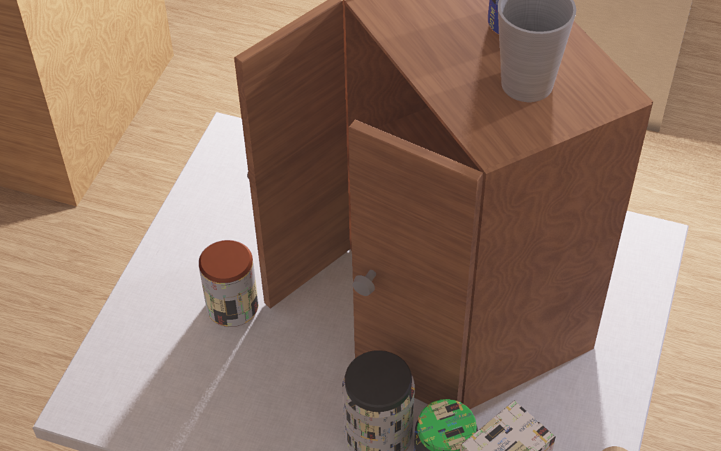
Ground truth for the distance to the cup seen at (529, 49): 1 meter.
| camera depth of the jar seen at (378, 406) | 1.2 meters |
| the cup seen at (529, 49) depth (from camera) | 1 meter |
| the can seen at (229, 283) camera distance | 1.3 meters |
